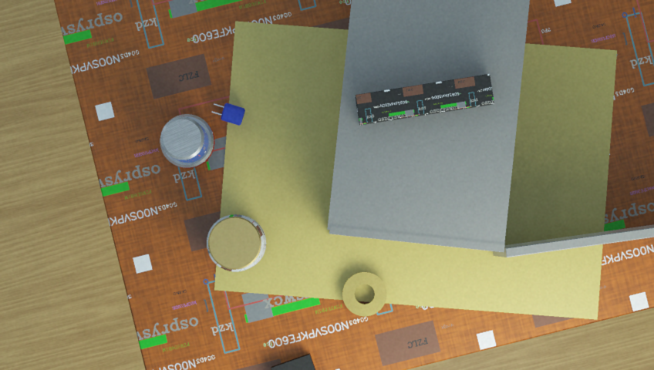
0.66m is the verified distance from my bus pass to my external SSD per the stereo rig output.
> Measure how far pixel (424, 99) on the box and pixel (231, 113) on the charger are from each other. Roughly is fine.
~0.4m
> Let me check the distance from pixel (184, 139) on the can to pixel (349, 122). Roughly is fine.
~0.3m
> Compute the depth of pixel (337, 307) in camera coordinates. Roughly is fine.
~3.1m
